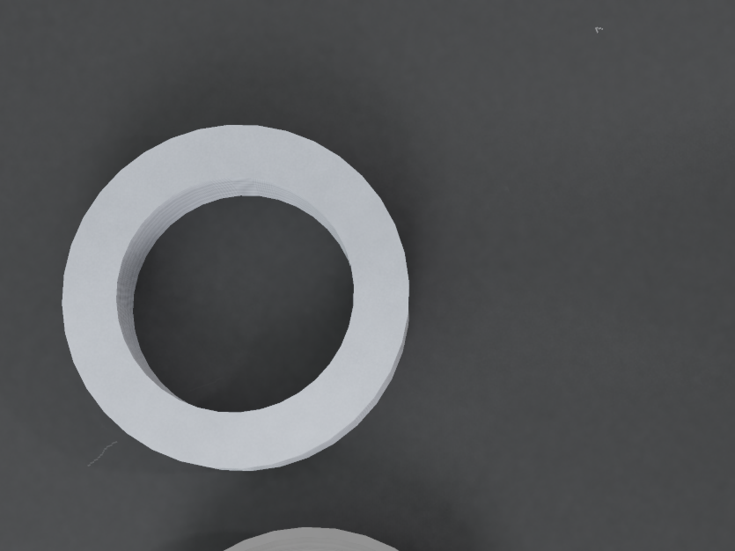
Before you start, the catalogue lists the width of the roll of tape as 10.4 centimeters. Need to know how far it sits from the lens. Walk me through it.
Physical span = 10.4 cm (your figure)
Edge pixels: (62, 297), (408, 297)
Apparent span = 408 − 62 = 346 px
Focal length ≈ 1250 px
Distance from the camera = focal length × physical span ÷ apparent span = 1250 × 10.4 ÷ 346 = 37.6 cm
